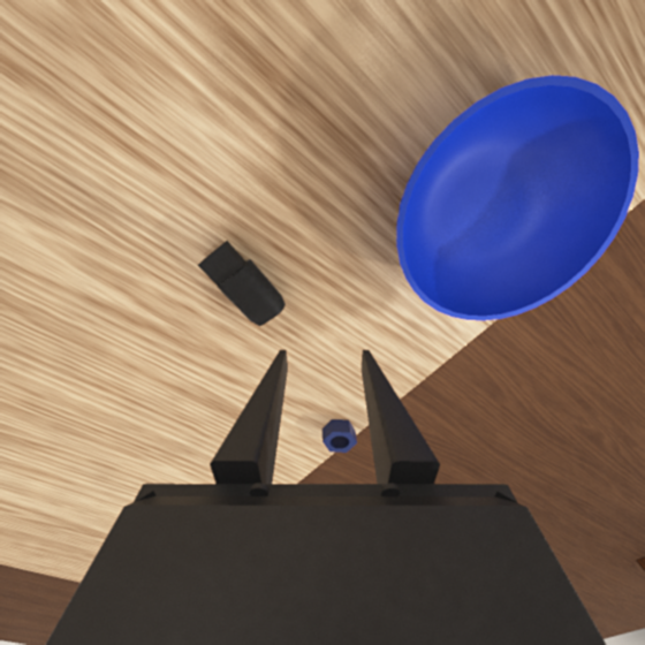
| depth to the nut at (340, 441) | 26 cm |
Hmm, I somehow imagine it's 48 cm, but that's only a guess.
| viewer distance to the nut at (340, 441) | 26 cm |
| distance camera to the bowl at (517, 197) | 16 cm |
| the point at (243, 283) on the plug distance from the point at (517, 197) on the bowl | 16 cm |
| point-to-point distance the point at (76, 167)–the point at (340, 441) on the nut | 26 cm |
